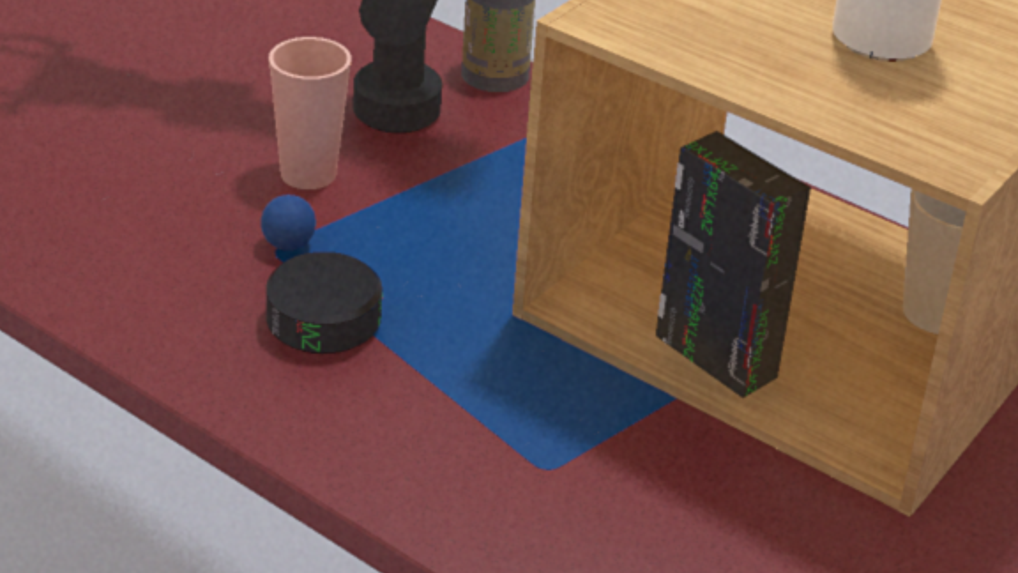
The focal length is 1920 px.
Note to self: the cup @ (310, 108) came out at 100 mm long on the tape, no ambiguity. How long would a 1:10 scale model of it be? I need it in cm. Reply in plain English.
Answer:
It works out to 1cm.
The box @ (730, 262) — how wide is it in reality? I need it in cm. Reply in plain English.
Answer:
In reality, the box @ (730, 262) is 8cm wide.
